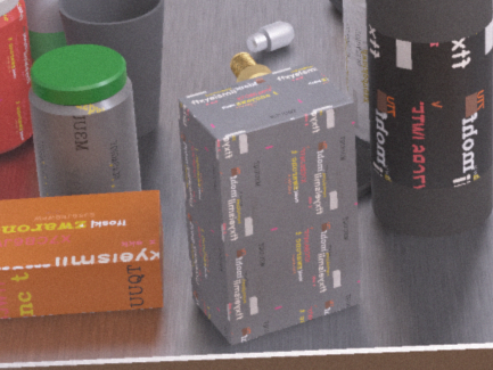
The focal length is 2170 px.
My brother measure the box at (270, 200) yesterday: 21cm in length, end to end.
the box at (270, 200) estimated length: 21cm
